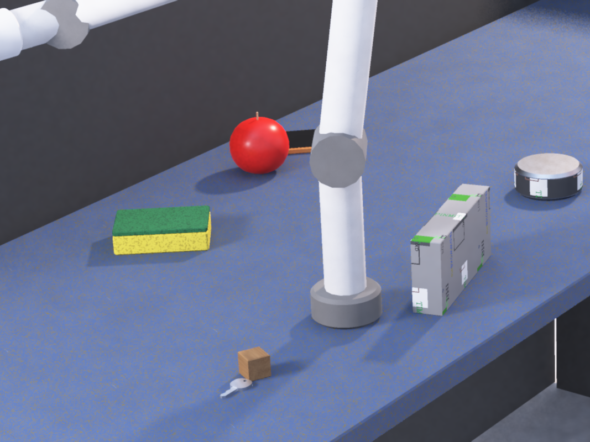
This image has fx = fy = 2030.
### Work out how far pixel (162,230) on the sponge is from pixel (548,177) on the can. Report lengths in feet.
about 1.6 feet

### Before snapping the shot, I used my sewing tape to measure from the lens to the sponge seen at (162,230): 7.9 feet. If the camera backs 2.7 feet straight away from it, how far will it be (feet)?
10.6 feet

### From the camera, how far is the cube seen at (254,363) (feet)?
about 6.8 feet

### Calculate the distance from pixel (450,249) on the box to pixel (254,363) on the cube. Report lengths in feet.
about 0.9 feet

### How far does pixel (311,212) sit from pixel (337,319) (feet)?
about 1.1 feet

